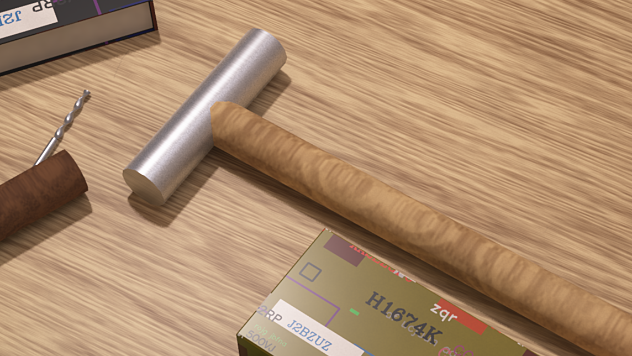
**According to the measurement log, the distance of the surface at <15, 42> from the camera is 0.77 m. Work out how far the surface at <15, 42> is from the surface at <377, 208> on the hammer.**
roughly 0.222 m

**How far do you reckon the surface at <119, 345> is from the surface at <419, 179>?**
roughly 0.176 m

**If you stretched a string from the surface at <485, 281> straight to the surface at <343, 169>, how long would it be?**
roughly 0.091 m

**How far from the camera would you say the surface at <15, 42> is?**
0.77 m

